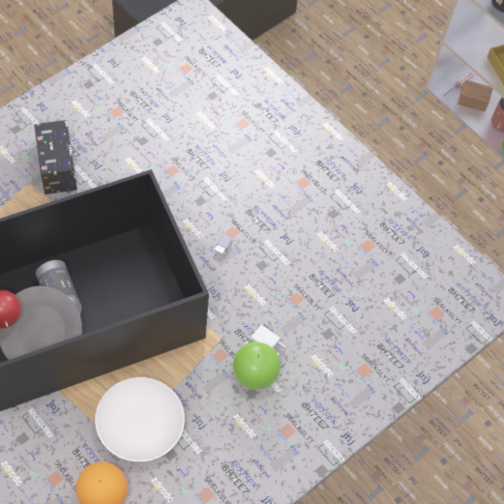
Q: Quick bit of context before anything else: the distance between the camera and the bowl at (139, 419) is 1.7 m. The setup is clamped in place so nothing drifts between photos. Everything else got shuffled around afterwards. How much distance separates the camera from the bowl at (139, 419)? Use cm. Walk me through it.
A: Depth = 170.0 cm (given)
So the depth is 170.0 cm.
